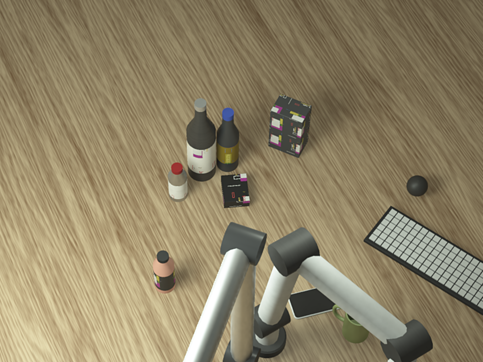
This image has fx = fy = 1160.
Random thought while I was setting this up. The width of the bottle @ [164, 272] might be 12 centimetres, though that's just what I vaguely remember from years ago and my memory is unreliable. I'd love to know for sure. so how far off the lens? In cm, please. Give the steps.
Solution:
Physical size ≈ 5.2 cm
Edges: (153, 272), (174, 271)
Apparent size = √((174 − 153)² + (272 − 271)²) = 21 px
Distance = focal length × physical size / apparent size = 1160 × 5.2 / 21 = 287.2 cm
